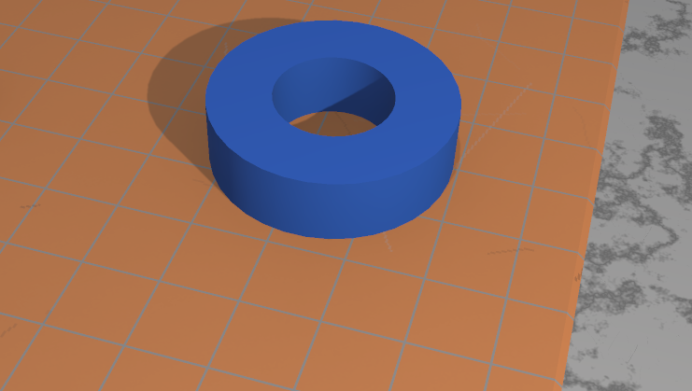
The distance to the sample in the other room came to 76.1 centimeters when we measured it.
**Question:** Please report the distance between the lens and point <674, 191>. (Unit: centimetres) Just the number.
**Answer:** 147.9

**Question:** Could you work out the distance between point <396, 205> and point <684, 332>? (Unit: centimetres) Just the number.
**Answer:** 112.4

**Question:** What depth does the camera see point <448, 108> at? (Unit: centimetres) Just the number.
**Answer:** 27.6

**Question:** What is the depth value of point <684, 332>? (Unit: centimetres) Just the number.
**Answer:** 130.4

